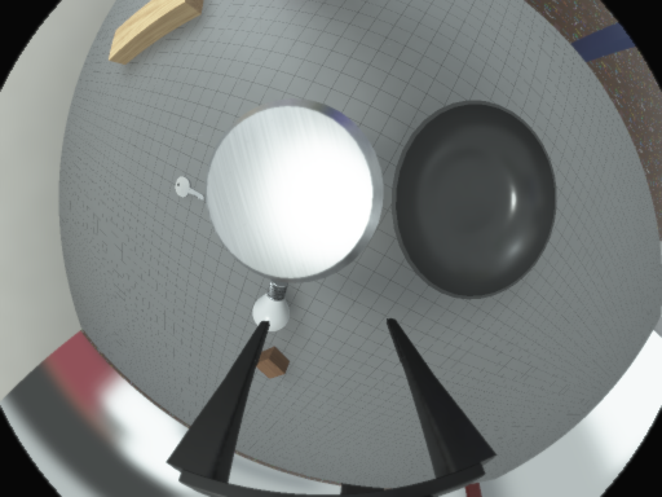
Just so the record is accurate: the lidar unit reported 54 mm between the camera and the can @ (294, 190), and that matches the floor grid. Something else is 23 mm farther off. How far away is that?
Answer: 77 mm
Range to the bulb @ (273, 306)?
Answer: 154 mm
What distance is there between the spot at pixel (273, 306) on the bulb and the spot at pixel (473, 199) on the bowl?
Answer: 158 mm
